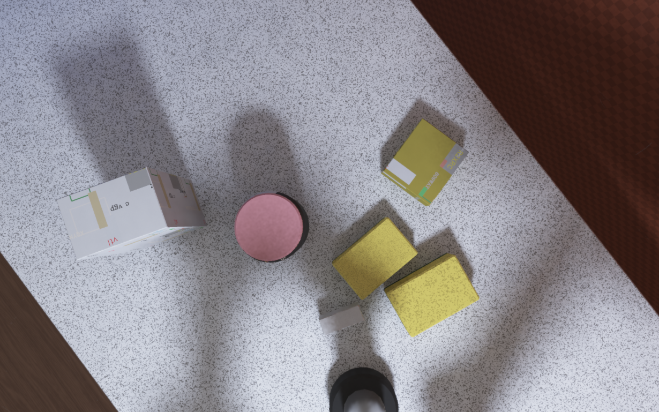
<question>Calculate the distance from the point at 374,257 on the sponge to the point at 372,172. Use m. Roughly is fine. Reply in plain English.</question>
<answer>Looks like 0.11 m.</answer>
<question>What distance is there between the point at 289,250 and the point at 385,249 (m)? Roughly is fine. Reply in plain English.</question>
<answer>Around 0.14 m, point to point.</answer>
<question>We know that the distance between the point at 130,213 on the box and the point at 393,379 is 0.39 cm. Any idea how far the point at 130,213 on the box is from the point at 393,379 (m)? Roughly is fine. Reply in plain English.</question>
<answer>0.39 cm can't be right. It looks like about 0.39 m.</answer>
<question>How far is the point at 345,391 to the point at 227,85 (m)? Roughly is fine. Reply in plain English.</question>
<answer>approx 0.42 m</answer>
